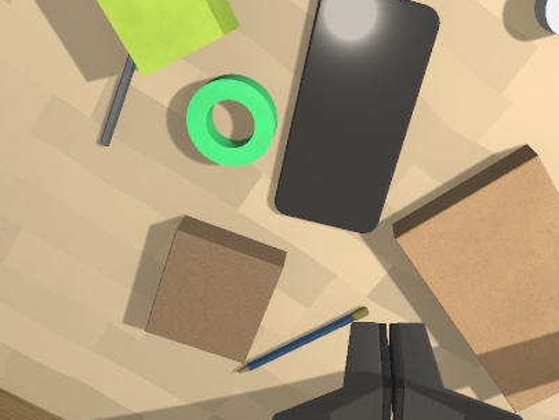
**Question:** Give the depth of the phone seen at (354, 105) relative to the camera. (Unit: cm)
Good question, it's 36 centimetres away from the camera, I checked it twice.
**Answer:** 36

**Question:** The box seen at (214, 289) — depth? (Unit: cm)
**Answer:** 40

